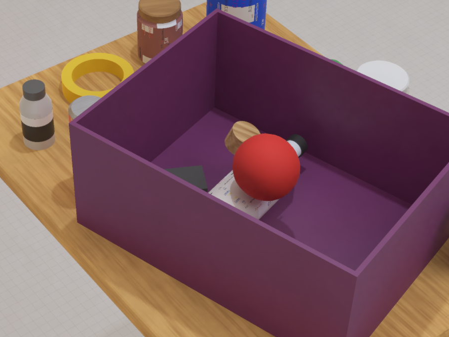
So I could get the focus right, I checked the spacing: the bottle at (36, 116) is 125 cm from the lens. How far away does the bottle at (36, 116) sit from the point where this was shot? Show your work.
Depth = 125.0 cm (as stated)
No estimate is needed, so the answer is 125.0 cm.
